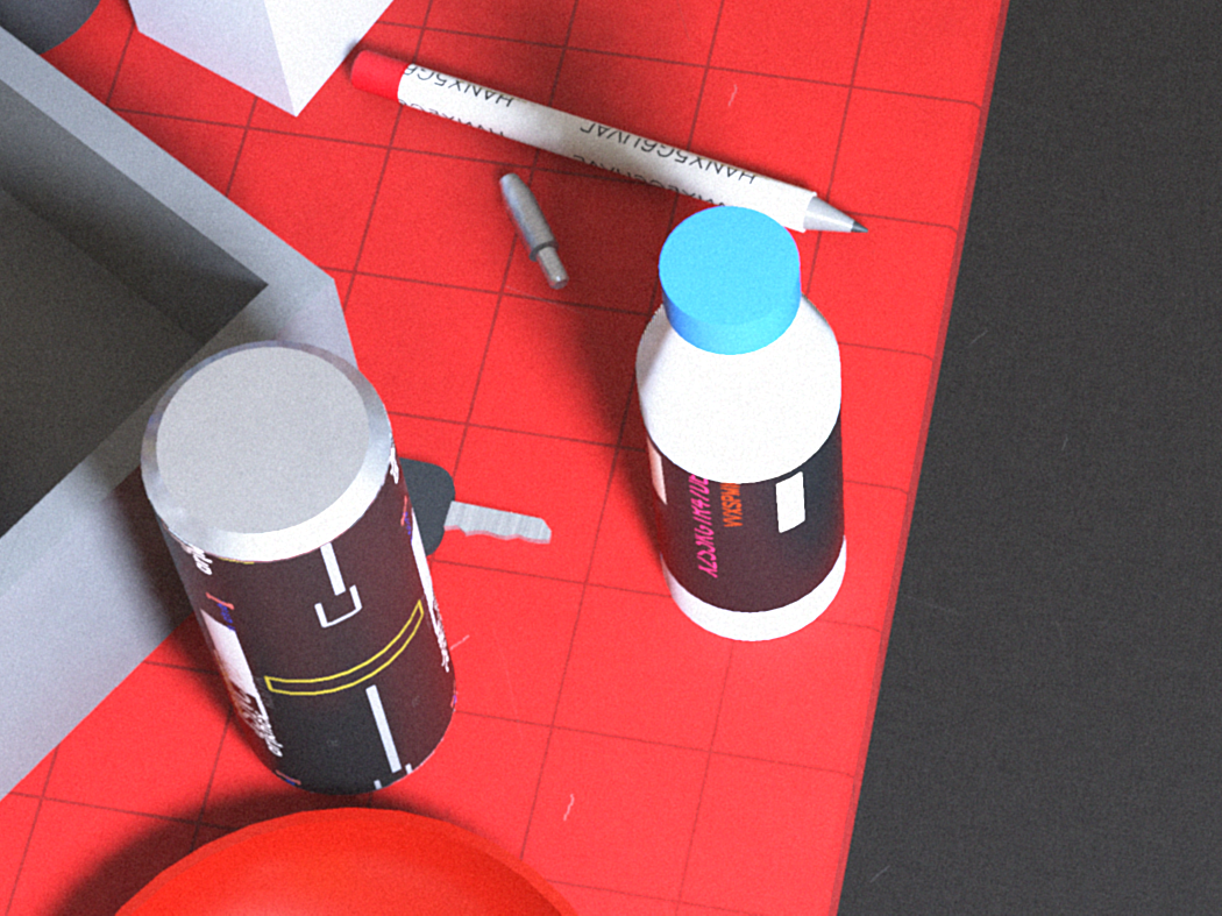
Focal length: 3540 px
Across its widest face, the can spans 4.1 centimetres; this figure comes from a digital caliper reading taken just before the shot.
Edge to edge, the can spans 4.1 centimetres.
